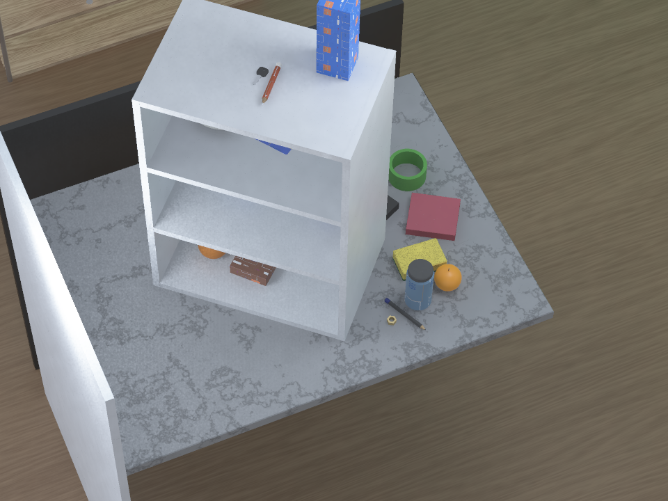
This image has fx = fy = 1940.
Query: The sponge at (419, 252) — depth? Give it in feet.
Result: The distance from the camera to the sponge at (419, 252) is 14.9 ft.
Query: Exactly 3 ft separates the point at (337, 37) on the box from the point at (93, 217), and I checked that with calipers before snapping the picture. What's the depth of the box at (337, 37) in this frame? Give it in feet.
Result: The z-distance from the camera to the box at (337, 37) is 11.6 ft.
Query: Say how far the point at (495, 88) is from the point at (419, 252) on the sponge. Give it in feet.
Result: The 3D distance between the point at (419, 252) on the sponge and the point at (495, 88) comes to 4.8 ft.
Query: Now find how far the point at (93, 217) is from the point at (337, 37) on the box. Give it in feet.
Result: From the point at (337, 37) on the box to the point at (93, 217) it is 3 ft.
